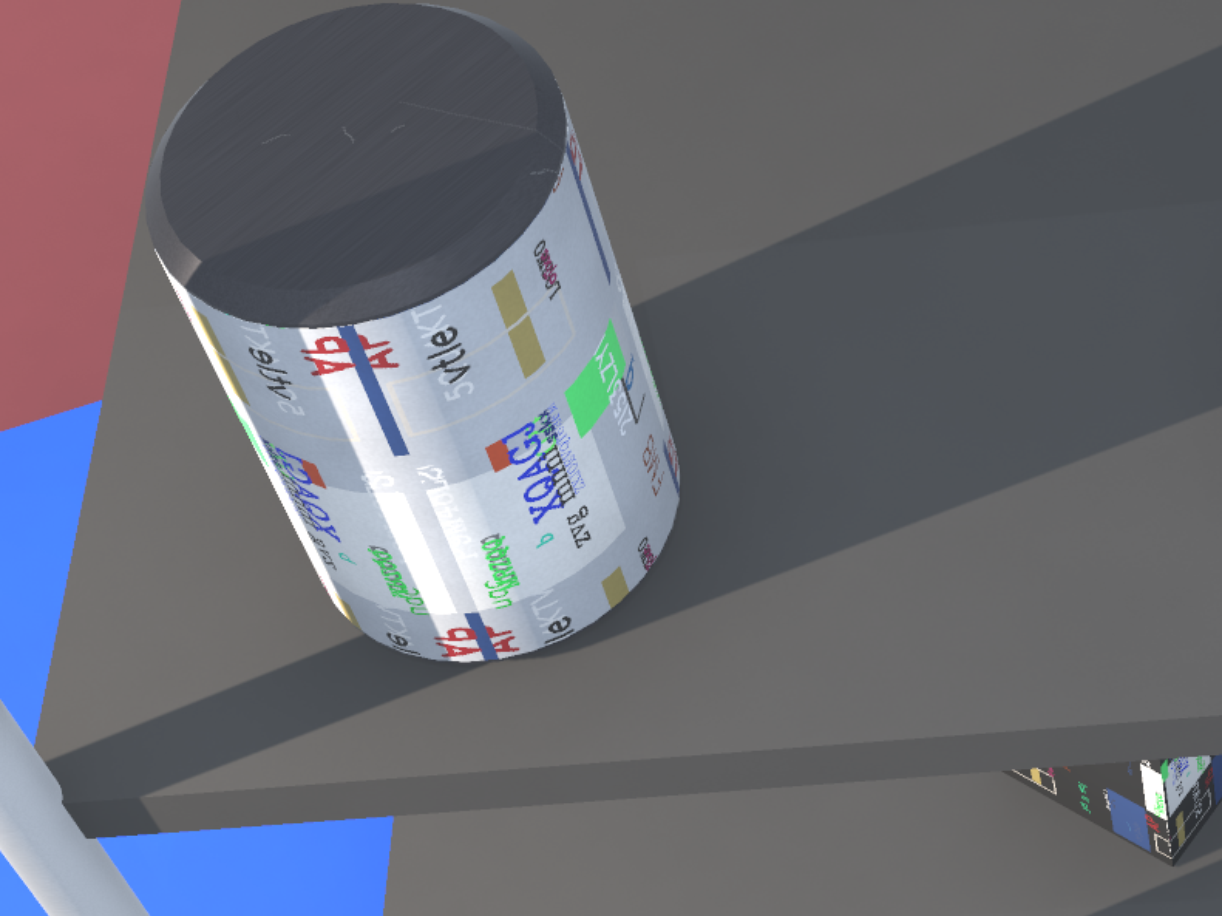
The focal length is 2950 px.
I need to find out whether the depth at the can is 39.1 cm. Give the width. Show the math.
Depth ≈ 51.9 cm
Edge pixels: (243, 425), (609, 242)
Size in pixels = √((609 − 243)² + (425 − 242)²) = 409 px
Actual size = depth × size in pixels / focal length = 51.9 × 409 / 2950 = 7.2 cm
